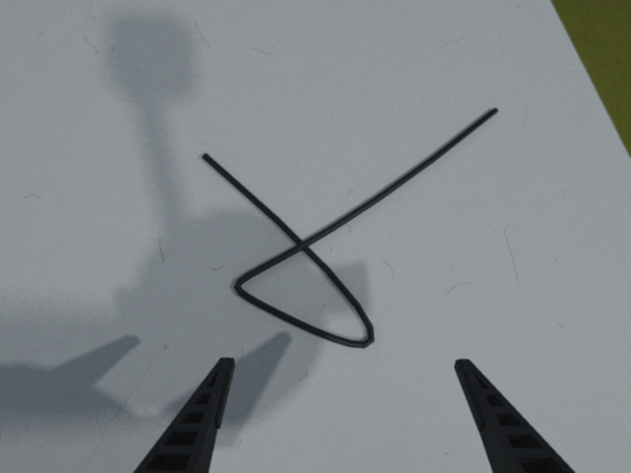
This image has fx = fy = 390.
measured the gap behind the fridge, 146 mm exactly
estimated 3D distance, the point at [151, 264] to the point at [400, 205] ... 145 mm
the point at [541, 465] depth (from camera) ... 108 mm
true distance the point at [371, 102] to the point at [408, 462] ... 210 mm
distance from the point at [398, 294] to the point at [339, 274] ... 36 mm
